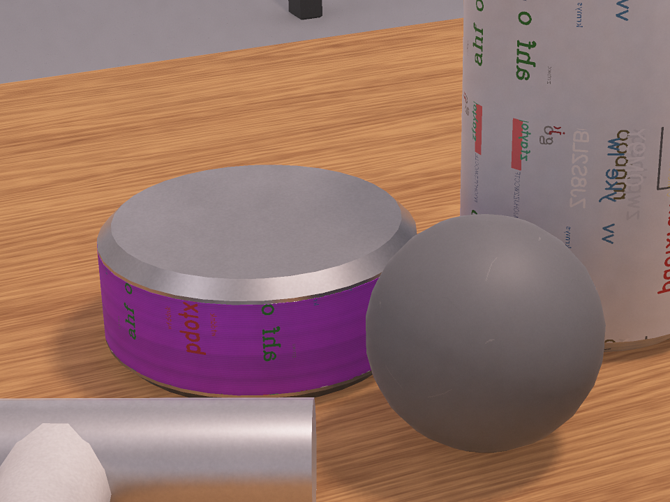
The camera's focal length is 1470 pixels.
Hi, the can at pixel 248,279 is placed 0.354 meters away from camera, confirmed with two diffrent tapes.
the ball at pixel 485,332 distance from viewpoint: 0.315 meters.
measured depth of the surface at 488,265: 0.32 meters.
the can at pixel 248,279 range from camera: 0.354 meters.
